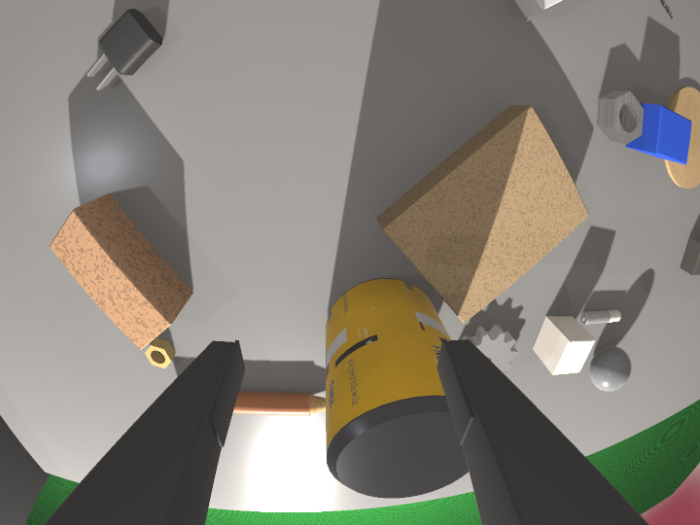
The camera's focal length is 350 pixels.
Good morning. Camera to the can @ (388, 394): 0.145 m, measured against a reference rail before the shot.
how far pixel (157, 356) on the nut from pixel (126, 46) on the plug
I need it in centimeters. 24.6 centimetres.
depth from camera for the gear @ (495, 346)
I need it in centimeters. 27.1 centimetres.
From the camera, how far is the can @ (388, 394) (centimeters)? 14.5 centimetres.
